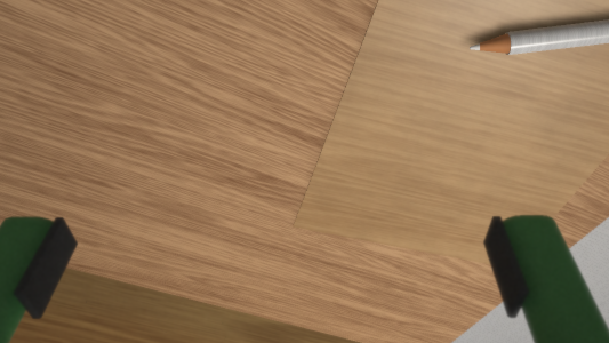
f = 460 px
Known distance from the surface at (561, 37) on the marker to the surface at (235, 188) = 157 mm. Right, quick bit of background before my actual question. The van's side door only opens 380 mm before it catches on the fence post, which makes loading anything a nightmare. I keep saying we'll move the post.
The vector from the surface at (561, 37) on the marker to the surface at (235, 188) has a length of 157 mm.
